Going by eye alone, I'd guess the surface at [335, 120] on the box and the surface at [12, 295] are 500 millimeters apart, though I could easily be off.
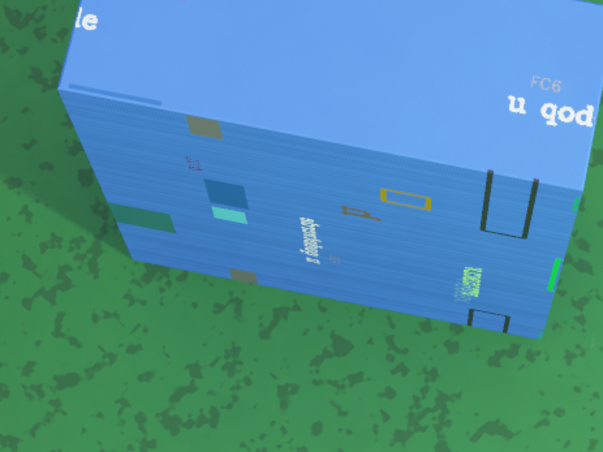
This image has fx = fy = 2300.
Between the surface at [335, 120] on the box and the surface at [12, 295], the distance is 261 millimeters.
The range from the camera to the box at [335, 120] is 736 millimeters.
